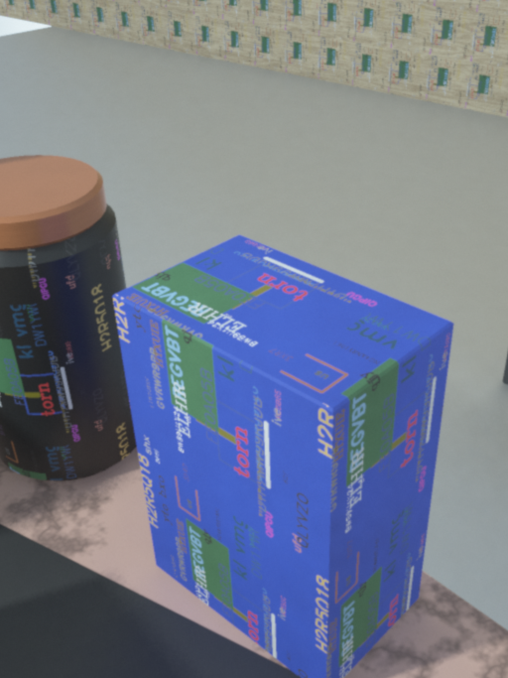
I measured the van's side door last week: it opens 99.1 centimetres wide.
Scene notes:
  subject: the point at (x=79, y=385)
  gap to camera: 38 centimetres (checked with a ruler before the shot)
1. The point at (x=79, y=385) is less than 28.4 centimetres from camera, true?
No.
